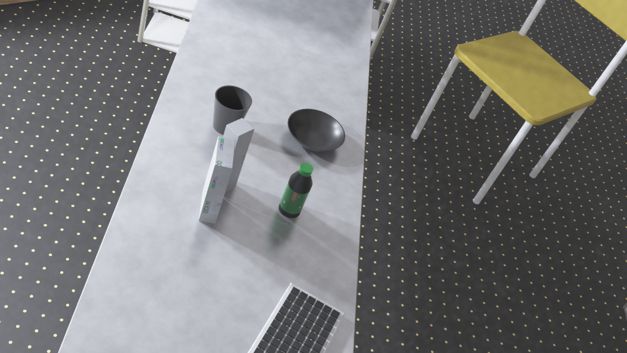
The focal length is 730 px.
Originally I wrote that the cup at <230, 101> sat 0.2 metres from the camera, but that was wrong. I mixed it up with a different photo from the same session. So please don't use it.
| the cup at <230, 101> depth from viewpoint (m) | 1.8 |
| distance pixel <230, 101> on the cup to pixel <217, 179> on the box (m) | 0.4 |
